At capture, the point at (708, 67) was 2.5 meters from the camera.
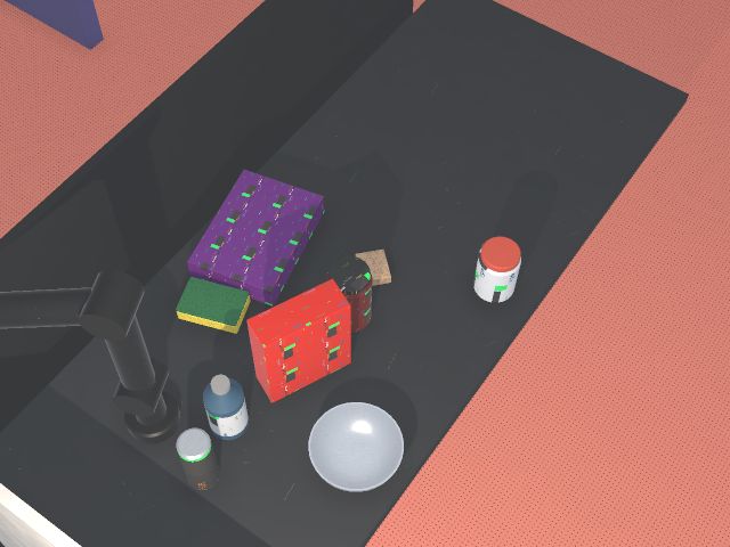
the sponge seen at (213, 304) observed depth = 1.5 meters.
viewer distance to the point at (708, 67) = 2.5 meters.
